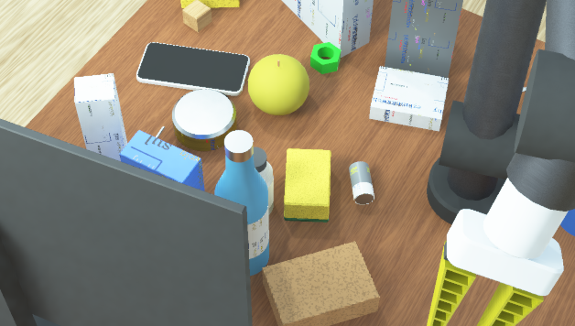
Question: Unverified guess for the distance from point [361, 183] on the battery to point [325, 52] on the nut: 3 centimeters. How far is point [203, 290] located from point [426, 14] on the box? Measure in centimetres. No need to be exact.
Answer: Approximately 59 centimeters

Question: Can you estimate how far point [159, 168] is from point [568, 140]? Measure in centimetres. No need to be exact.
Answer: Approximately 53 centimeters

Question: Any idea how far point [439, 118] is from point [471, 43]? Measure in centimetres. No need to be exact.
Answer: Approximately 17 centimeters

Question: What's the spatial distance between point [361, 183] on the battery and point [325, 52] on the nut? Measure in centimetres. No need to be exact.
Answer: Approximately 24 centimeters

